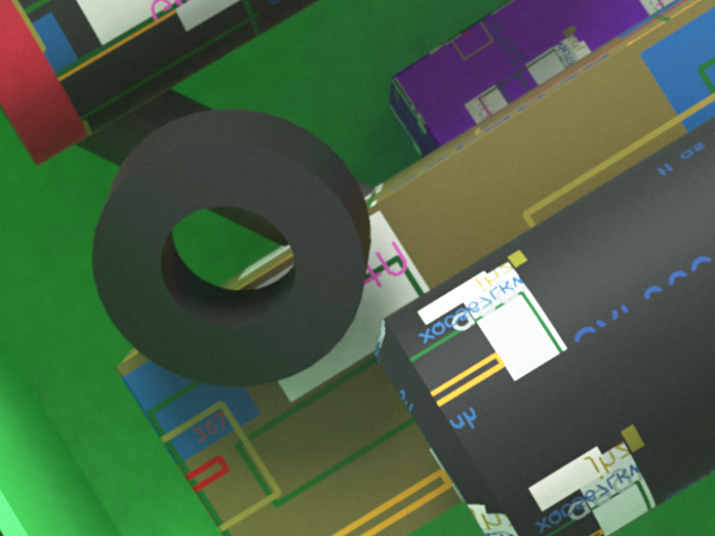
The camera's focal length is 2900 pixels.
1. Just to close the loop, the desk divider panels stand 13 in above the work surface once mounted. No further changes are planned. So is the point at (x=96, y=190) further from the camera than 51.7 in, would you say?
nope
